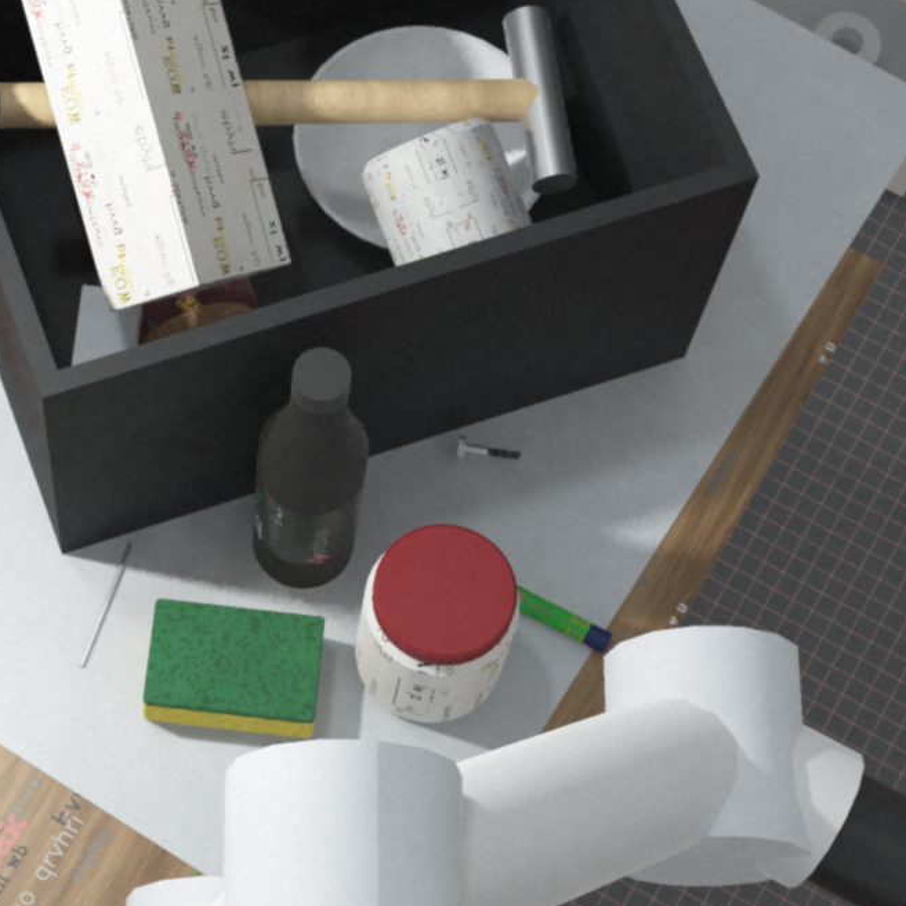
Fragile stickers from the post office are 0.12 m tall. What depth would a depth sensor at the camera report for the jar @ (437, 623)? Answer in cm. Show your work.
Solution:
True size: about 8.4 cm
Edge pixels: (361, 606), (511, 639)
Size in the image = sqrt((511 - 361)^2 + (639 - 606)^2) = 154 px
Focal length: about 2570 px
Depth = focal length * true size / size in the image = 2570 * 8.4 / 154 = 140.2 cm
